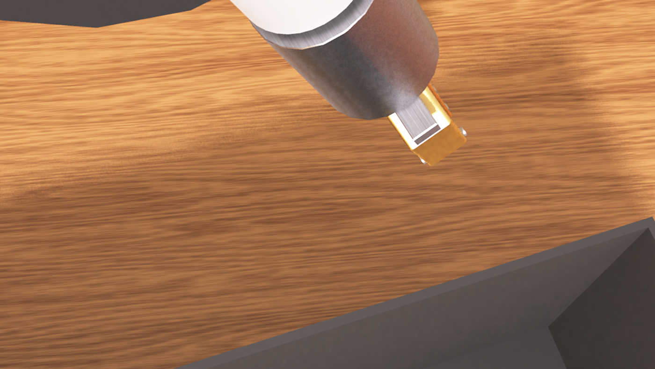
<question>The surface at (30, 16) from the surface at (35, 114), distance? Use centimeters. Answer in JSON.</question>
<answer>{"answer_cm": 41}</answer>
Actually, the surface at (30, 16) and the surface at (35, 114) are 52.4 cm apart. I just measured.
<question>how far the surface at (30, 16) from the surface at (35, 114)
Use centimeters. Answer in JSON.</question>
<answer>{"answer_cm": 52.4}</answer>
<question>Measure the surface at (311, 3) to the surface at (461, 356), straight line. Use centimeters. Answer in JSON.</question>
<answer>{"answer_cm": 40.5}</answer>
